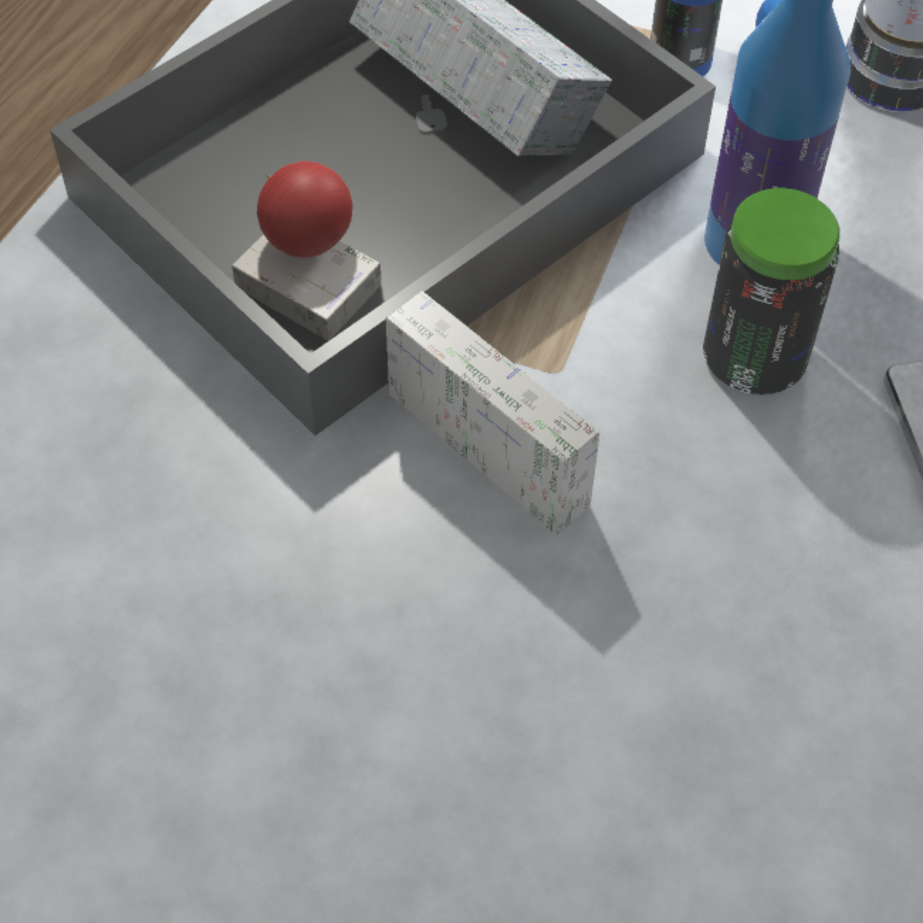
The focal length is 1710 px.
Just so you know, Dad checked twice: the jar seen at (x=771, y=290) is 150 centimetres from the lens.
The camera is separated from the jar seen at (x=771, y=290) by 150 centimetres.
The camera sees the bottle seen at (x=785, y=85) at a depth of 151 centimetres.
